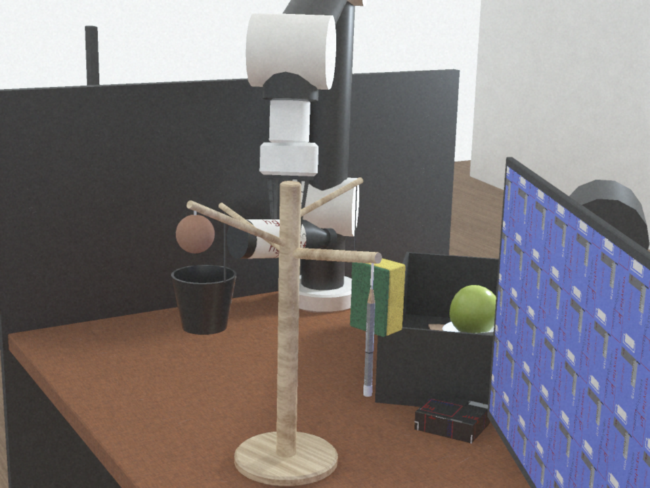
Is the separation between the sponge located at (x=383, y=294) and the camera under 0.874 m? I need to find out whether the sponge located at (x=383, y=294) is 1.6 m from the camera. no
